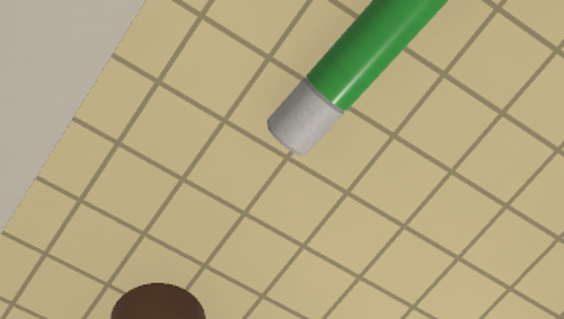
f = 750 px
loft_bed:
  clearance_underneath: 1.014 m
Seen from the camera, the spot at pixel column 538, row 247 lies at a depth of 0.207 m.
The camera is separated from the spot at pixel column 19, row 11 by 0.161 m.
